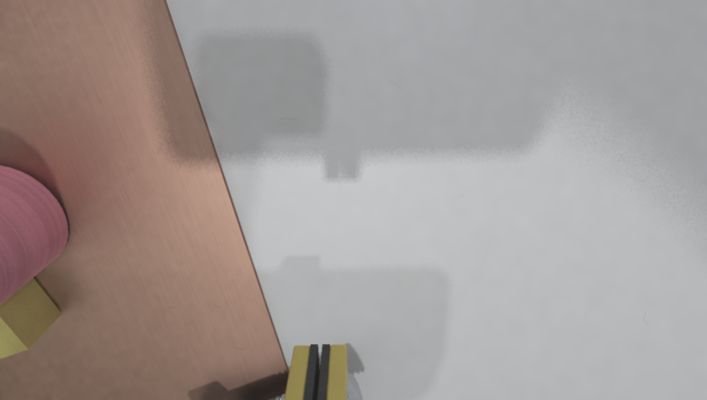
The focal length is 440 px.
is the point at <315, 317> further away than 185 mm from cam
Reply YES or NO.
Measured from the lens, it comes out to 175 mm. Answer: NO.
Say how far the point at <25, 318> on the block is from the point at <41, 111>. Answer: 74 mm.
